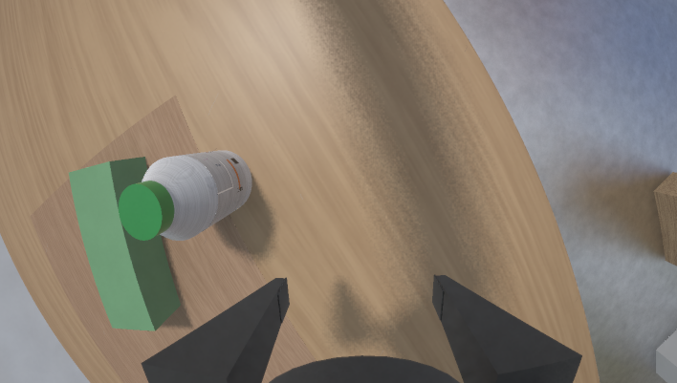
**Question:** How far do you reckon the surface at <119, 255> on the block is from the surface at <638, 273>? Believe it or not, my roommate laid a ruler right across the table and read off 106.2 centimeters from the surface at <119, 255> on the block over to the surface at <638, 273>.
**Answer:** 106.2 centimeters.

